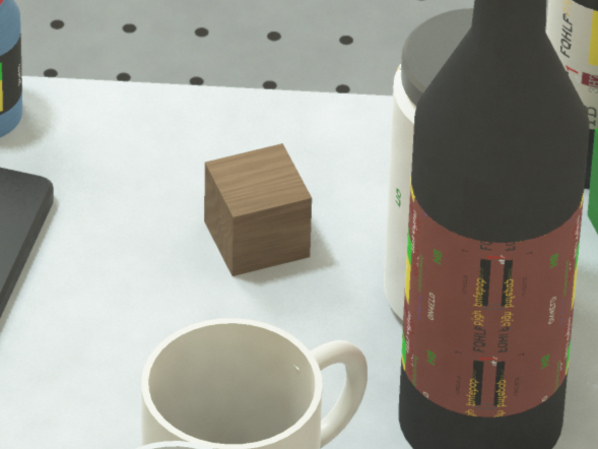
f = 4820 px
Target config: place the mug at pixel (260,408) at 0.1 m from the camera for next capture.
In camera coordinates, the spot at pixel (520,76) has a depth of 2.04 m.
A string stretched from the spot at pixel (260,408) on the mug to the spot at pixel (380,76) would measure 1.32 m.
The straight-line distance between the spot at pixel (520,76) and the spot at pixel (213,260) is 0.29 m.
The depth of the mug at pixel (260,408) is 2.17 m.
